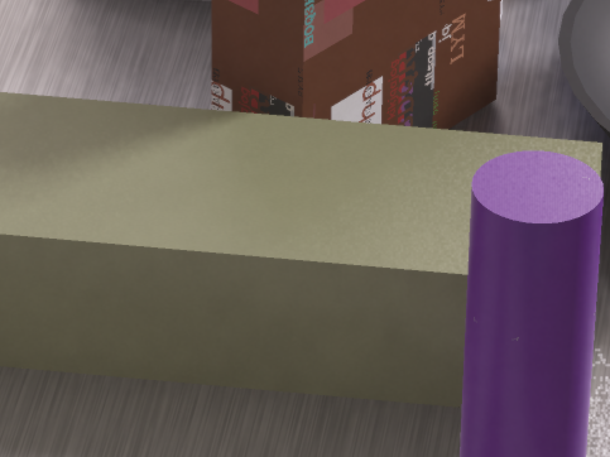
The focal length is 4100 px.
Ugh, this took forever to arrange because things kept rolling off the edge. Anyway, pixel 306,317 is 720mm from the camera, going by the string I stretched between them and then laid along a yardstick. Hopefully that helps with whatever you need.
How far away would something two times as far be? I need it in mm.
1440
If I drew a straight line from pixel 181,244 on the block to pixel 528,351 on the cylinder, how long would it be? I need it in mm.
78
